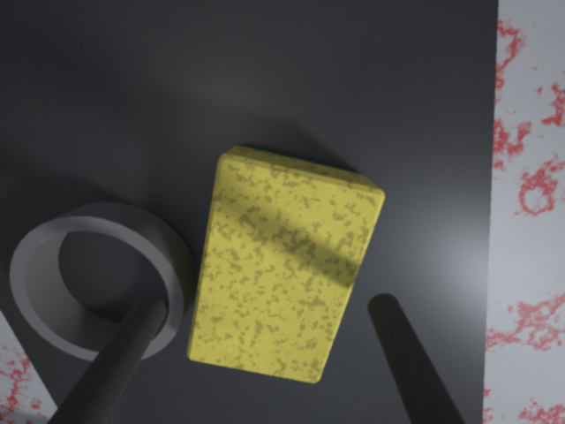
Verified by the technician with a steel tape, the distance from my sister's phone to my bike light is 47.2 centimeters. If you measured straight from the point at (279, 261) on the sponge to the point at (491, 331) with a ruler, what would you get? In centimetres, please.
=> 16.1 centimeters
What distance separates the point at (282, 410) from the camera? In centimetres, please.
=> 21.5 centimeters
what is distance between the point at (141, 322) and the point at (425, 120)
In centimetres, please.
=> 15.8 centimeters
